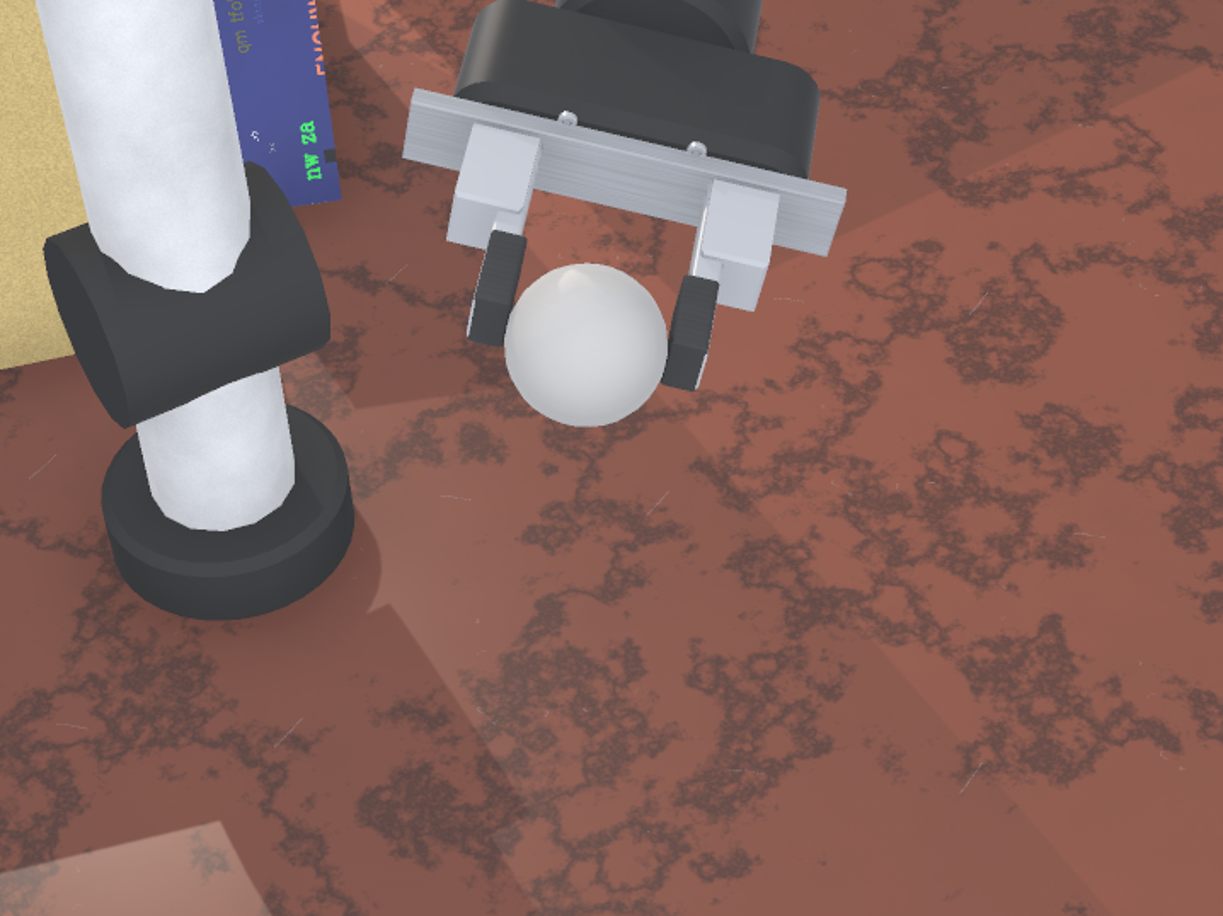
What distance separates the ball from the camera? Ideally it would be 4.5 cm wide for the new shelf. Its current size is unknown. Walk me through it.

Actual span ≈ 3.9 cm
Edge pixels: (505, 345), (666, 345)
Span in pixels = 666 - 505 = 161 px
Focal length ≈ 2660 px
Distance from the camera = focal length · actual span / span in pixels = 2660 · 3.9 / 161 = 64.4 cm
